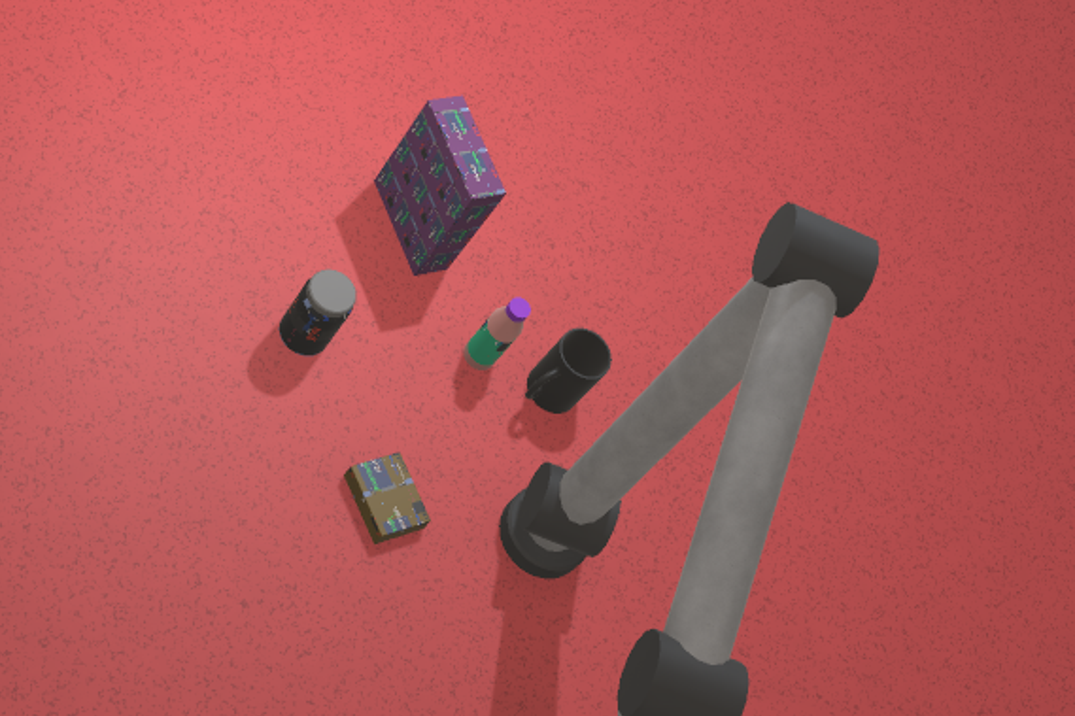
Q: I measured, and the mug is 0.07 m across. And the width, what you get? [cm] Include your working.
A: Physical size = 7.0 cm (given)
There's nothing to calculate: the width is 7.0 cm.
